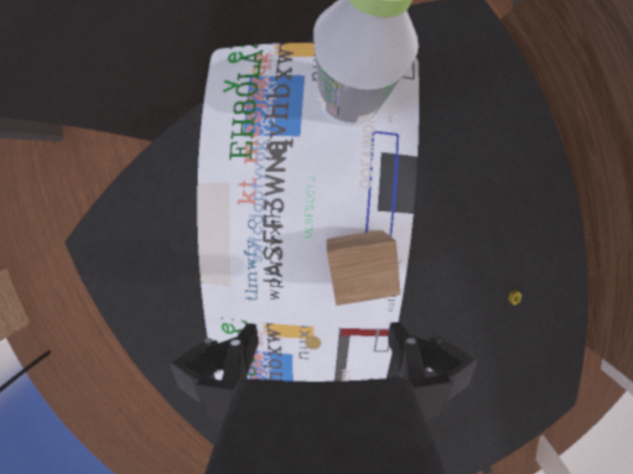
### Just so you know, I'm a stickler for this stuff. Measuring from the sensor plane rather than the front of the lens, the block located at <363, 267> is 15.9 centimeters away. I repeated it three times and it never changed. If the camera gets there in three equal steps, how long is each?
5.3 centimeters

